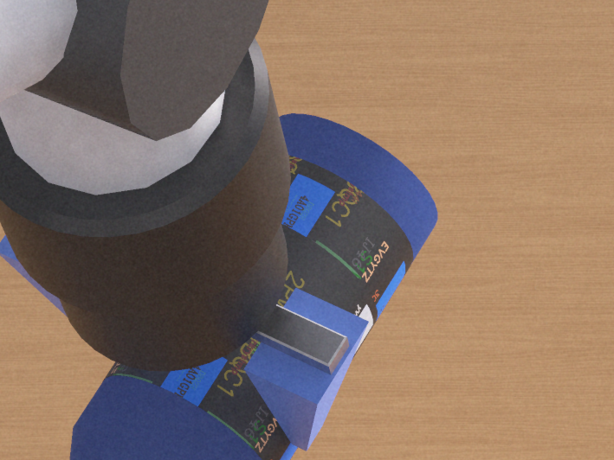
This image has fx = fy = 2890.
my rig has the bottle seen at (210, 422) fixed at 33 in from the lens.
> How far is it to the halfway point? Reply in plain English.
It works out to 16.5 in.
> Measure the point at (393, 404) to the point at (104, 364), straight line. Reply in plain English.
As the crow flies, the point at (393, 404) to the point at (104, 364) is 10.2 in.
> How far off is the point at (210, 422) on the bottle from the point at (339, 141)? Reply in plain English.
The 3D distance between the point at (210, 422) on the bottle and the point at (339, 141) comes to 3.9 in.
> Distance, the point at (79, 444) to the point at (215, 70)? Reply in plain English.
A straight line from the point at (79, 444) to the point at (215, 70) would be 8.4 in long.
